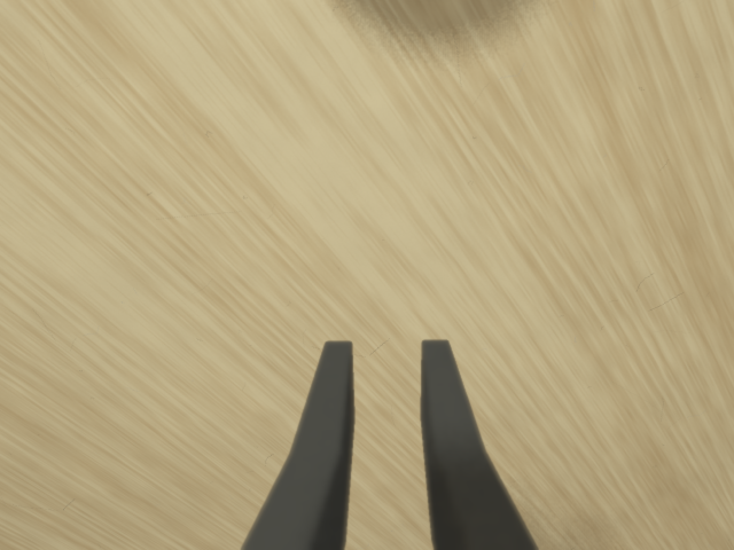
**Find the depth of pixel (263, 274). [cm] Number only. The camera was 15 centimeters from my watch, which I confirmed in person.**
32.9

